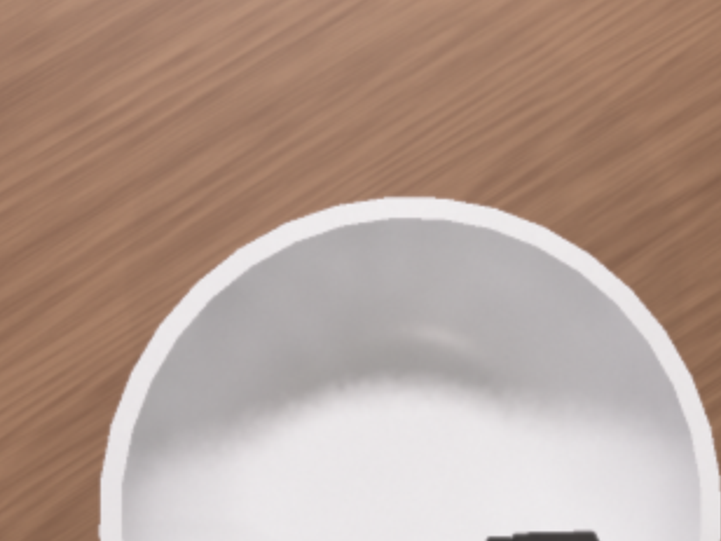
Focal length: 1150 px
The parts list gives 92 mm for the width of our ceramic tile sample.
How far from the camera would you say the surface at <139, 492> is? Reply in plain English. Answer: Its depth is about 167 mm.
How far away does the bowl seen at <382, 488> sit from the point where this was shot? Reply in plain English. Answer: Close to 188 mm.
